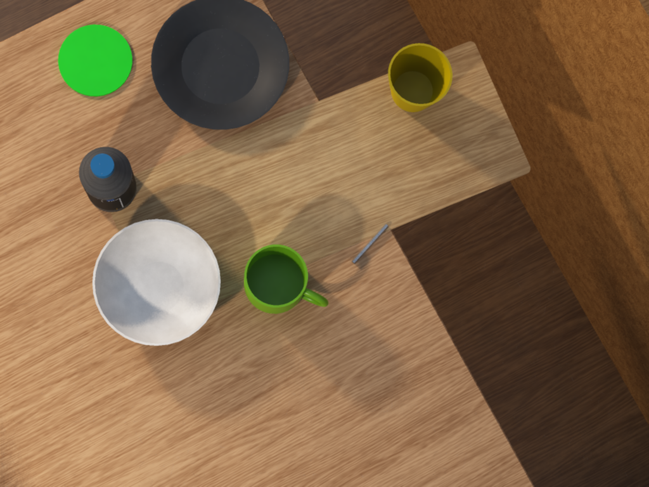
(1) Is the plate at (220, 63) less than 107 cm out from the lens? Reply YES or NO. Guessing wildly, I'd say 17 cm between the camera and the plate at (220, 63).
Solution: NO
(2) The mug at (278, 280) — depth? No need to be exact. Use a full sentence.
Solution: In camera coordinates, the mug at (278, 280) has a depth of 205 cm.
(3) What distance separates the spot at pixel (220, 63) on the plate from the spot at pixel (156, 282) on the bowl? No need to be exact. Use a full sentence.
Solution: The direct distance between the spot at pixel (220, 63) on the plate and the spot at pixel (156, 282) on the bowl works out to 32 cm.
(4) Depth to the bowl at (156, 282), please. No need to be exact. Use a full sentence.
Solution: Along the camera's viewing axis, the bowl at (156, 282) is 204 cm out.
